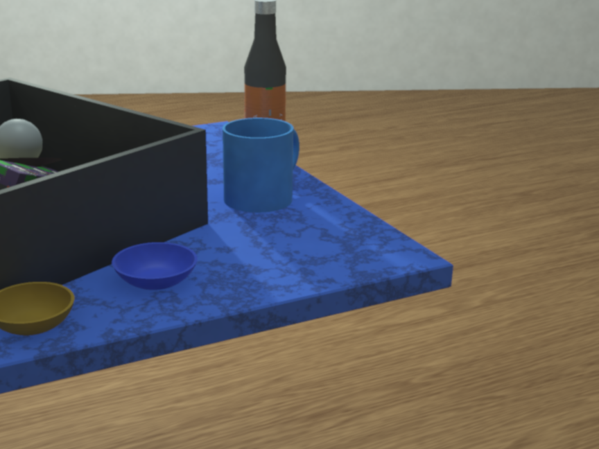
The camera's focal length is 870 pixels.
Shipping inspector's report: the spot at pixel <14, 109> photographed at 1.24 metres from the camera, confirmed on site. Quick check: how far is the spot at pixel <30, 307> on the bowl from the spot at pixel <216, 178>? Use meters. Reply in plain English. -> Straight-line distance, the spot at pixel <30, 307> on the bowl to the spot at pixel <216, 178>: 0.42 metres.
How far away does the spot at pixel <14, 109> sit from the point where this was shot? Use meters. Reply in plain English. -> The spot at pixel <14, 109> has a depth from the camera of 1.24 metres.
